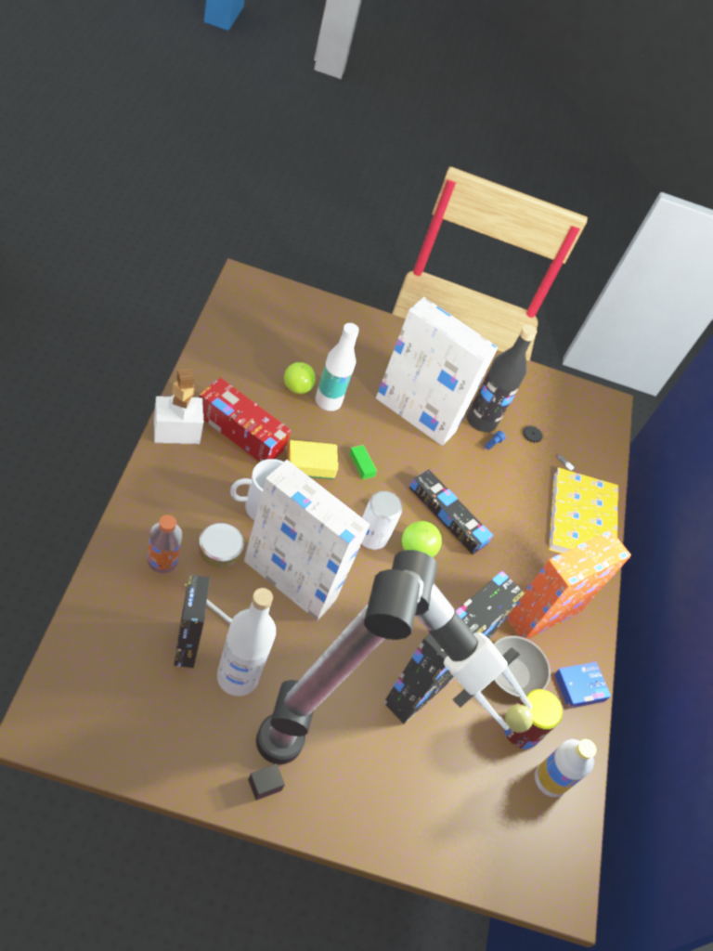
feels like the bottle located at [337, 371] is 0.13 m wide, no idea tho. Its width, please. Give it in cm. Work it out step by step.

Distance ≈ 207.3 cm
Edge pixels: (326, 362), (352, 371)
Size in pixels = √((352 - 326)² + (371 - 362)²) = 28 px
Focal length ≈ 980 px
Physical size = distance · size in pixels / focal length = 207.3 · 28 / 980 = 5.9 cm
